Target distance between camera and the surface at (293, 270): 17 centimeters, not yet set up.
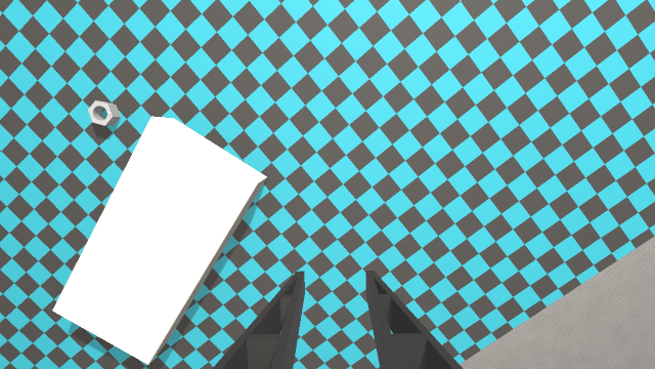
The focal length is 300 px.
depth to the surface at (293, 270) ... 24 centimeters
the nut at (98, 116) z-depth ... 22 centimeters
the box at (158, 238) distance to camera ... 21 centimeters
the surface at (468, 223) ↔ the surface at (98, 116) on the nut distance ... 29 centimeters
